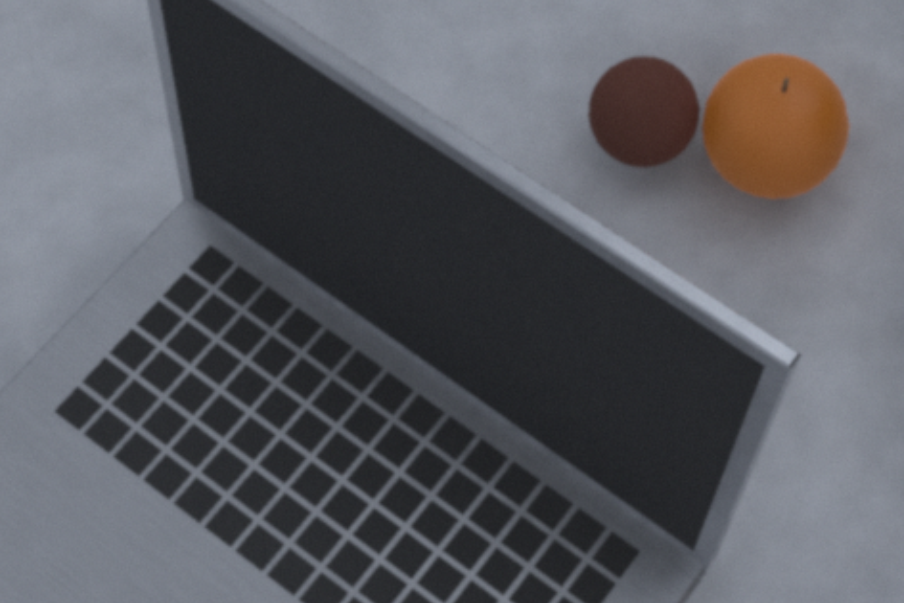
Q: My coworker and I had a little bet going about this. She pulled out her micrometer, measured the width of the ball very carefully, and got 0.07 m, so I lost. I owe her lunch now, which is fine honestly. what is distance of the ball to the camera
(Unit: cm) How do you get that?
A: Real span ≈ 7.0 cm (as stated)
Edges: (604, 150), (681, 73)
Span in the image = sqrt((681 - 604)^2 + (150 - 73)^2) = 109 px
Focal length ≈ 1750 px
Depth = focal length * real span / span in the image = 1750 * 7.0 / 109 = 112.4 cm
